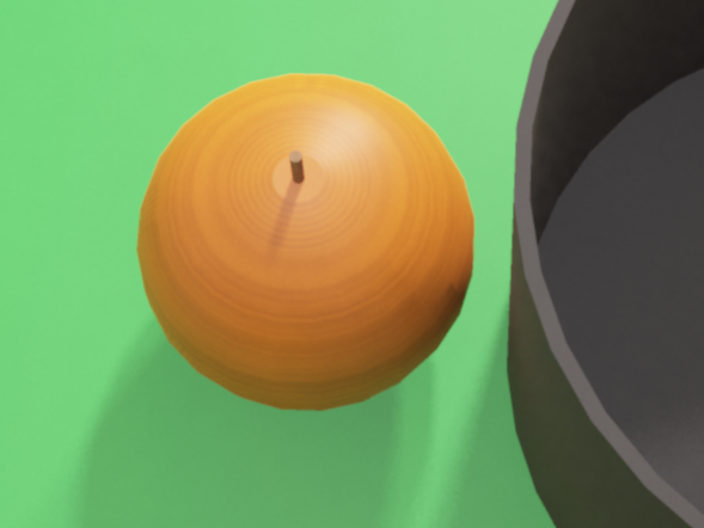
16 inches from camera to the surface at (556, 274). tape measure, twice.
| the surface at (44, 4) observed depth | 17.2 inches. |
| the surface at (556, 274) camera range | 16 inches. |
